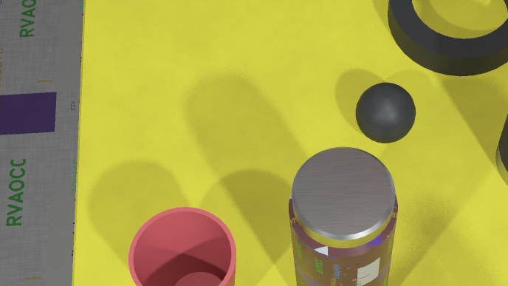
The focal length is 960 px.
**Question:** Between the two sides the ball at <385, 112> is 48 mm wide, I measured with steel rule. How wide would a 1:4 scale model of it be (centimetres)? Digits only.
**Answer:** 1.2

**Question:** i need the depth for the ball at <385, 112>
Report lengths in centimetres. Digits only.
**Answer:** 77.1

